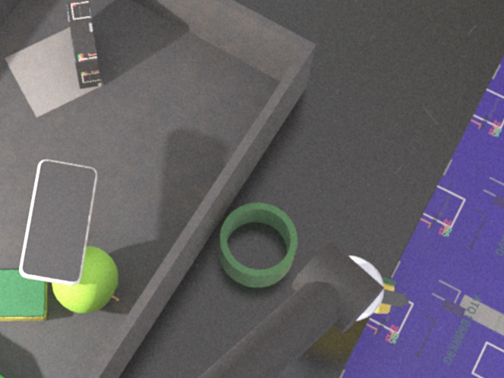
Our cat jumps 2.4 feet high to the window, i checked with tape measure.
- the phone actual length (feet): 0.5
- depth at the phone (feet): 4.3
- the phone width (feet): 0.2
